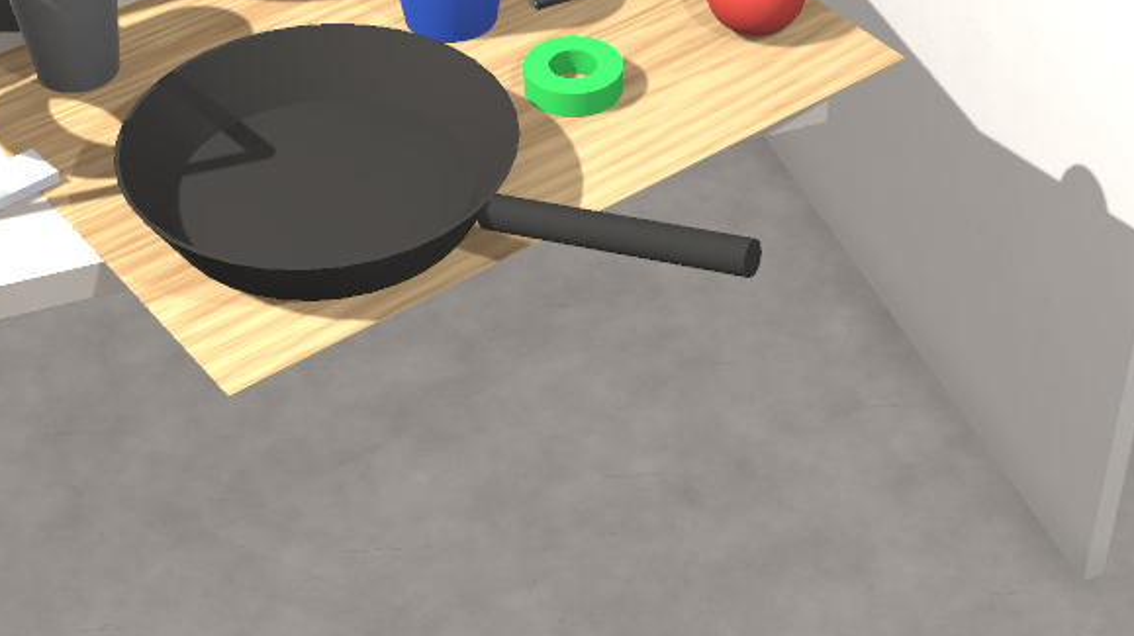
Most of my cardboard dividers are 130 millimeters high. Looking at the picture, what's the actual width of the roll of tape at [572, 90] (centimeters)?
6 cm.

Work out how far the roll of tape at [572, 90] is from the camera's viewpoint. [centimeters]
134 cm.

